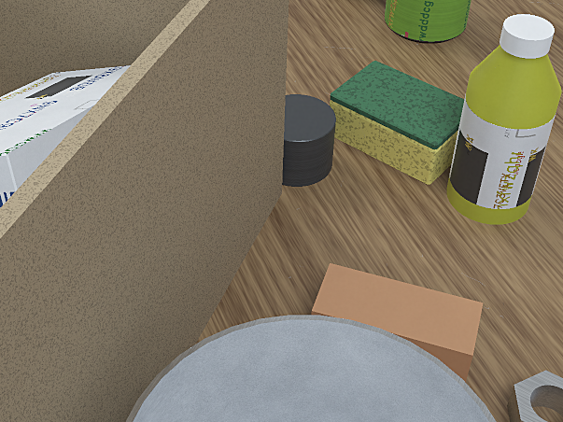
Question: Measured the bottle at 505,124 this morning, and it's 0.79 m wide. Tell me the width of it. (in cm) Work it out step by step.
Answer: 0.79 m can't be right, so I'll go by the picture.
Distance ≈ 56.3 cm
Opposite edges: (463, 106), (550, 130)
Apparent size = √((550 - 463)² + (130 - 106)²) = 90 px
Focal length ≈ 870 px
Physical size = distance × apparent size / focal length = 56.3 × 90 / 870 = 5.8 cm
